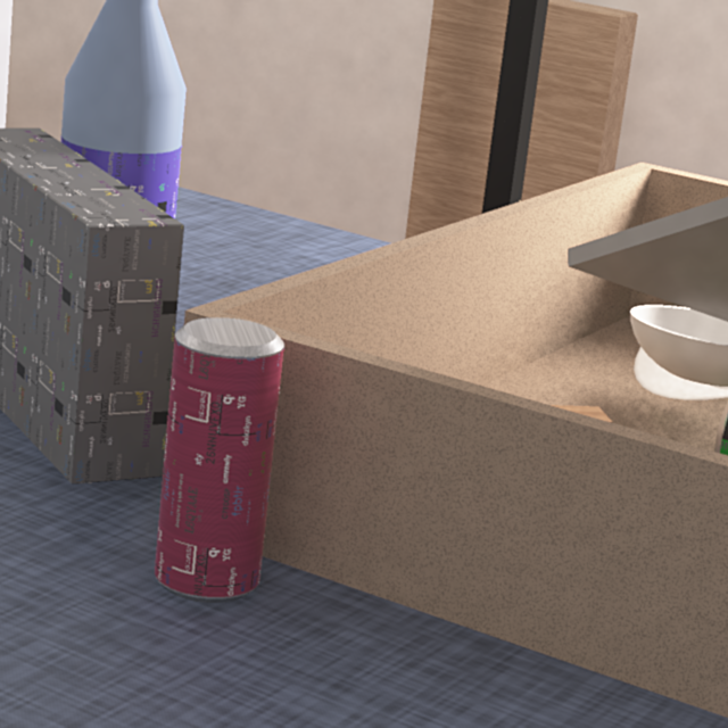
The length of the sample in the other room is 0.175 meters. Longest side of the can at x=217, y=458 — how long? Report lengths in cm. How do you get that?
Depth ≈ 102.2 cm
Edge pixels: (203, 602), (231, 319)
Span in the image = √((231 − 203)² + (602 − 319)²) = 284 px
Focal length ≈ 2080 px
Real span = depth × span in the image ÷ focal length = 102.2 × 284 ÷ 2080 = 14.0 cm
